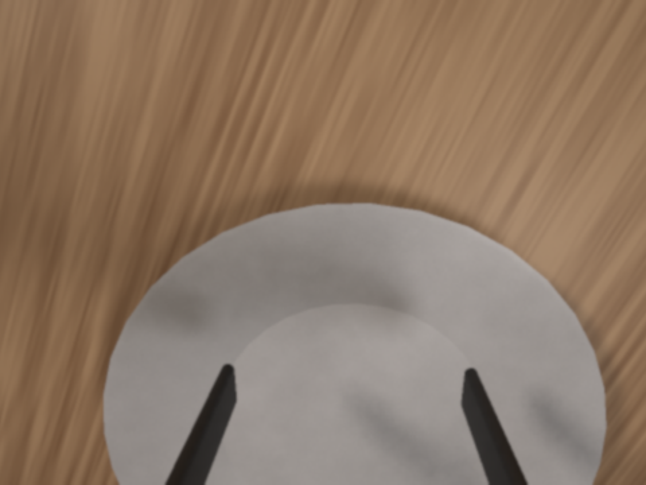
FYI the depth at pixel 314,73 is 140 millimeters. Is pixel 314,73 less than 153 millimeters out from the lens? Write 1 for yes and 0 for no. 1
